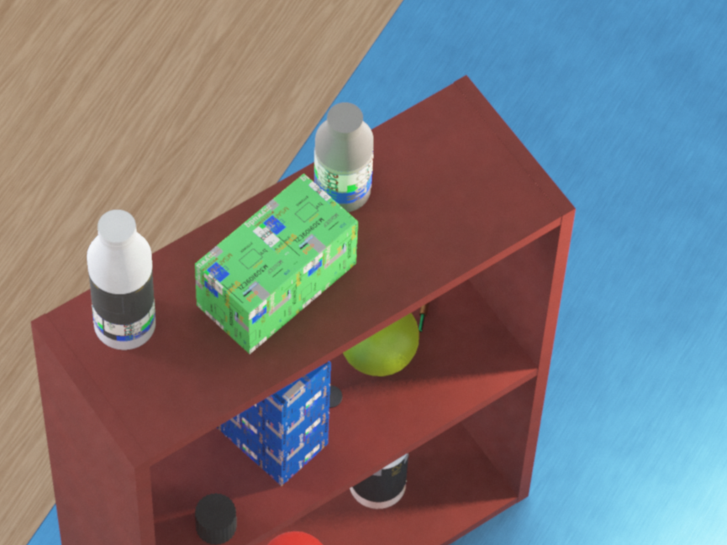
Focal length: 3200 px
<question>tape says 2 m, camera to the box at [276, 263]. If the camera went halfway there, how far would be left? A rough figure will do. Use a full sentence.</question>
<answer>That would be 1 m.</answer>
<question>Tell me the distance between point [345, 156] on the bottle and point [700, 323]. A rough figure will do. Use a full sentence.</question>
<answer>As the crow flies, point [345, 156] on the bottle to point [700, 323] is 0.6 m.</answer>
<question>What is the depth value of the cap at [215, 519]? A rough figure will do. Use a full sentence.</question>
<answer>The cap at [215, 519] has a depth from the camera of 2.2 m.</answer>
